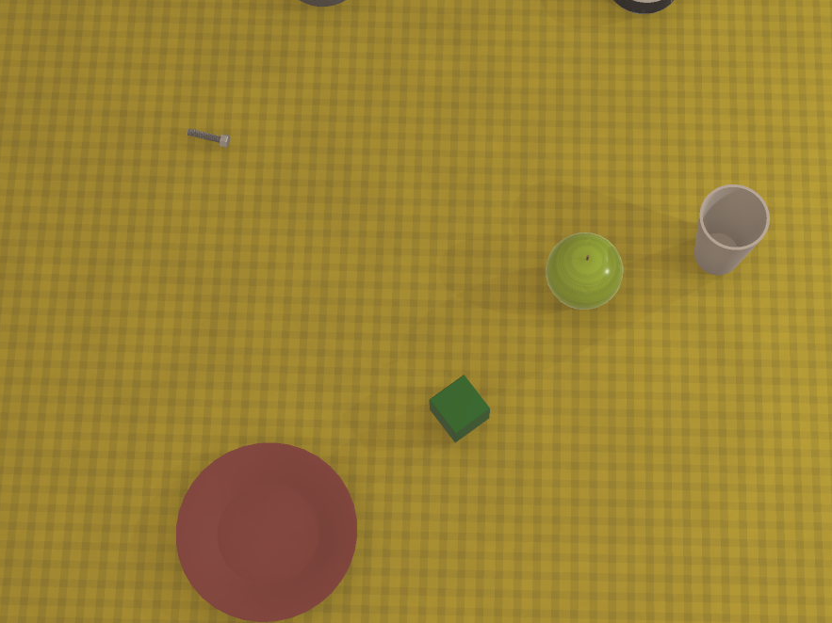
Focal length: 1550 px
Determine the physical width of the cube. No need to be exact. Measured across, the cube comes to 5 cm.
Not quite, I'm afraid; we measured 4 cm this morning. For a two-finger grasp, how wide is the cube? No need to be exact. Width-wise, the cube comes in at 4 cm.
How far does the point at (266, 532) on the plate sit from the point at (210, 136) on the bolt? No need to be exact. The vector from the point at (210, 136) on the bolt to the point at (266, 532) on the plate has a length of 37 cm.
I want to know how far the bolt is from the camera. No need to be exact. The camera sees the bolt at a depth of 140 cm.
